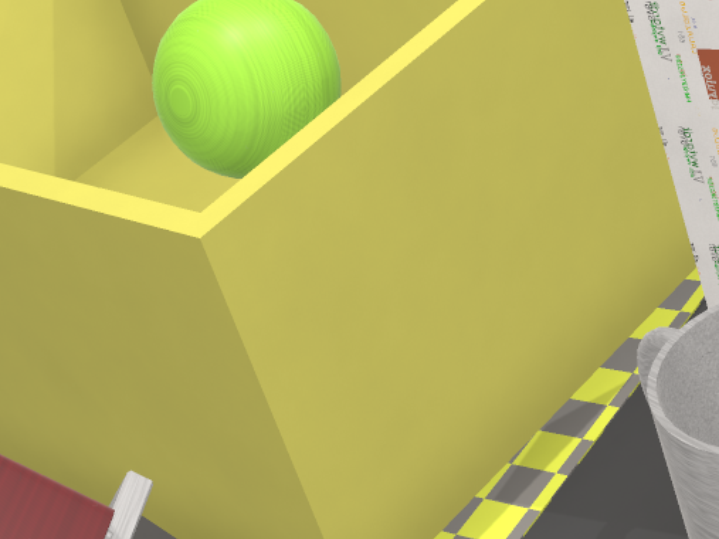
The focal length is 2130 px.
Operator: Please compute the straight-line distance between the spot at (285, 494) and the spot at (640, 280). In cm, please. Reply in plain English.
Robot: Straight line: 19.2 cm.
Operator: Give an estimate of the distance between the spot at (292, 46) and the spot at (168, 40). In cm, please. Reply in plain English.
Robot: Roughly 5.5 cm in a straight line.
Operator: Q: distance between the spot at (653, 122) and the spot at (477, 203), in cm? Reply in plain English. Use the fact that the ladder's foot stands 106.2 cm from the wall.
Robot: Roughly 10.6 cm.
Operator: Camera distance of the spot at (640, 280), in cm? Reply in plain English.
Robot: It's 85.9 cm away.
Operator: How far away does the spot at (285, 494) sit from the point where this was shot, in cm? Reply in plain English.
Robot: 75 cm or so.
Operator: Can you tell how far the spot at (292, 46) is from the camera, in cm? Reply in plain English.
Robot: Somewhere near 87.3 cm.
